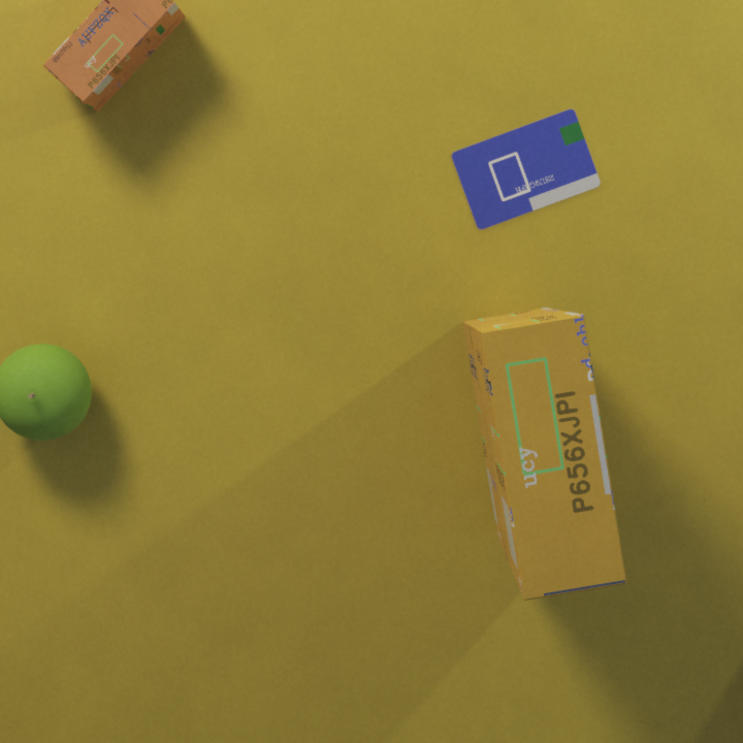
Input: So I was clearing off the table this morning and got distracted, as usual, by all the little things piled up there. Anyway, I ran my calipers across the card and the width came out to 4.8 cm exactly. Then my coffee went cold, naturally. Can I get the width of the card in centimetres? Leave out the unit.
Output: 4.8
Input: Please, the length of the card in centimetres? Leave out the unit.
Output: 7.7
